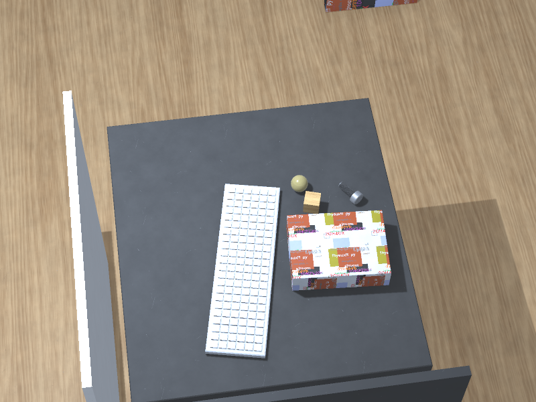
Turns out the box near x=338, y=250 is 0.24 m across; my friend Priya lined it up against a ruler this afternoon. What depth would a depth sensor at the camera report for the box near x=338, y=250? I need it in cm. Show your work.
Physical size ~ 24.0 cm (from the question)
Opposite edges: (288, 253), (387, 247)
Size in the image = sqrt((387 - 288)**2 + (253 - 247)**2) = 99 px
Focal length ~ 1170 px
Depth = focal length * physical size / size in the image = 1170 * 24.0 / 99 = 283.6 cm
